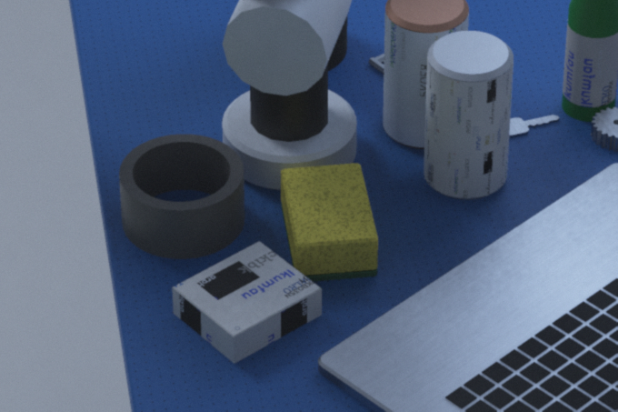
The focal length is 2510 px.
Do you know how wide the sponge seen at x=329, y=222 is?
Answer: 0.07 m
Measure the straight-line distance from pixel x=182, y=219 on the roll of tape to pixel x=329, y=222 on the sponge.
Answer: 0.11 m
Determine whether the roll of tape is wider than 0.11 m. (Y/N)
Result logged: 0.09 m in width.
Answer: N
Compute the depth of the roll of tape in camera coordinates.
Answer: 1.81 m
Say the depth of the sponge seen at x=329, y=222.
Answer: 1.81 m
